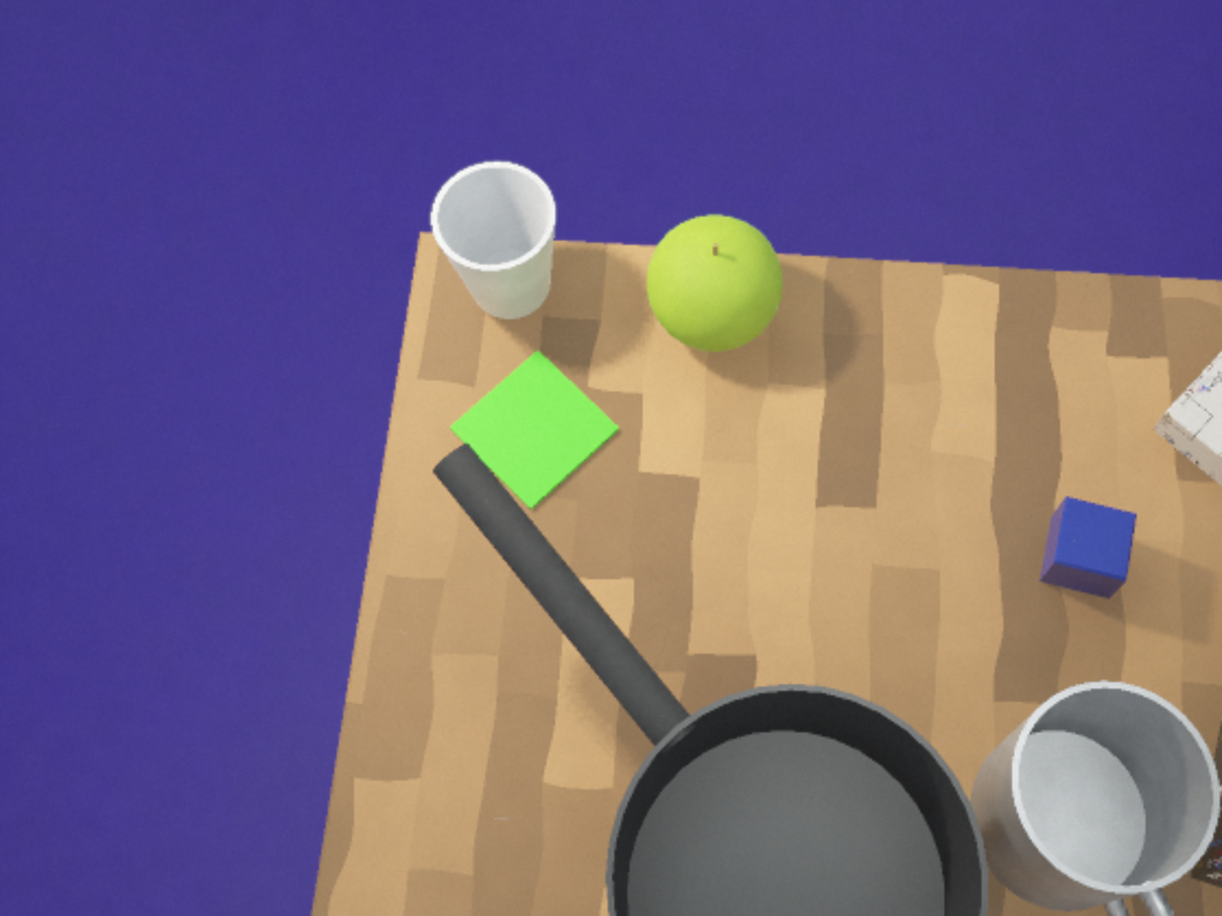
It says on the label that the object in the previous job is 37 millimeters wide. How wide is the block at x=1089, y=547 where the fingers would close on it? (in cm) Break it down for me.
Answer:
Depth ≈ 78.5 cm
Opposite edges: (1049, 537), (1129, 557)
Size in the image = √((1129 - 1049)² + (557 - 537)²) = 82 px
Focal length ≈ 1500 px
True size = depth · size in the image / focal length = 78.5 · 82 / 1500 = 4.3 cm
